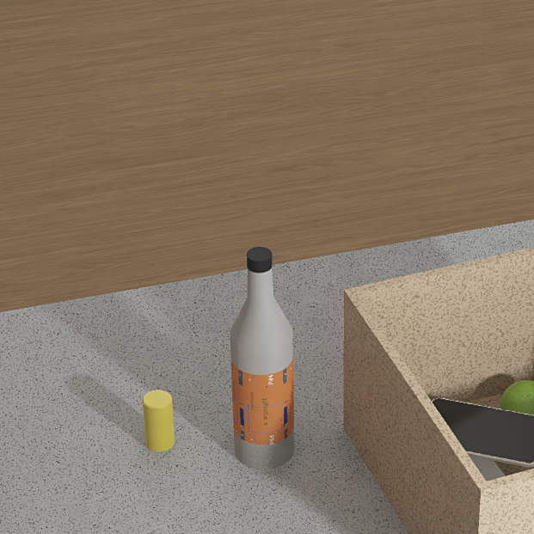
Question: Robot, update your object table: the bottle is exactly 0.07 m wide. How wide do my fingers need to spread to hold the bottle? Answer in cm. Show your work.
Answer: True size = 7.0 cm (given)
No estimate is needed, so the answer is 7.0 cm.
